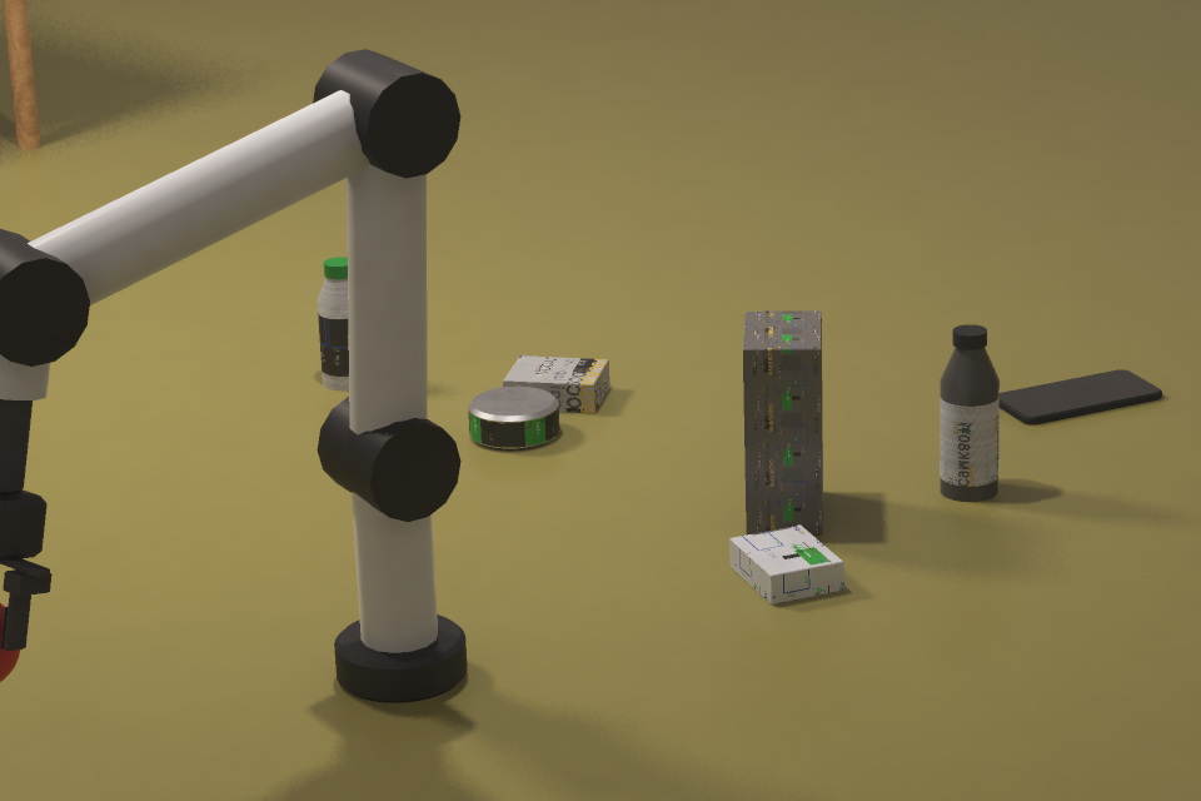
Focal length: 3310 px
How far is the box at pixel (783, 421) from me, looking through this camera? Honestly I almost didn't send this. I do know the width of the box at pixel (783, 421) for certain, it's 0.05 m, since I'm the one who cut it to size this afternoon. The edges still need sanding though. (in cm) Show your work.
Real size ≈ 5.0 cm (from the question)
Edge pixels: (745, 423), (822, 422)
Apparent size = sqrt((822 - 745)^2 + (423 - 422)^2) = 77 px
Distance = focal length * real size / apparent size = 3310 * 5.0 / 77 = 214.9 cm
